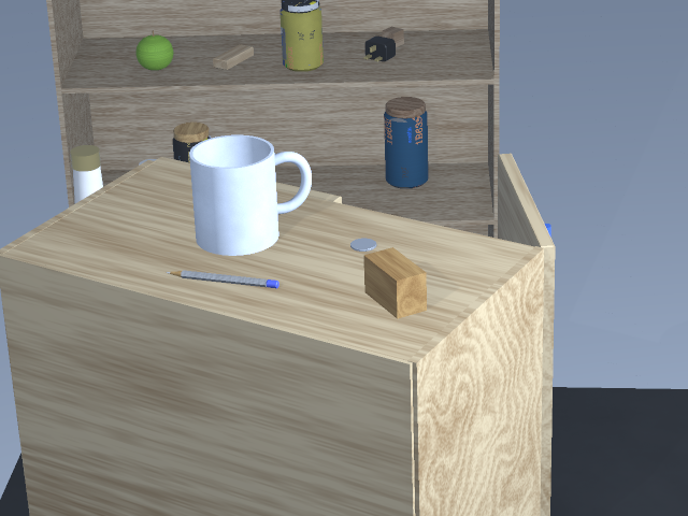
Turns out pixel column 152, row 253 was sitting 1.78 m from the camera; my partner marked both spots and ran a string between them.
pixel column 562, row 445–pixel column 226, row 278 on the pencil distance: 0.51 m.
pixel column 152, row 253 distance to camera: 1.78 m.
